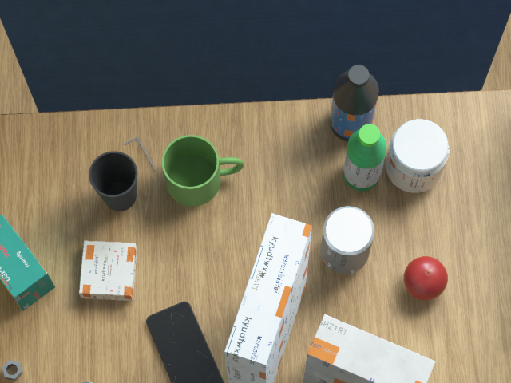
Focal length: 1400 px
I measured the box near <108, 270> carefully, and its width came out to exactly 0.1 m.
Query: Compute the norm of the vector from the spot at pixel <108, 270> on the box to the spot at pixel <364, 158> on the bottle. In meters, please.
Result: 0.53 m
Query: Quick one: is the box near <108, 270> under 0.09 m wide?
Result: no
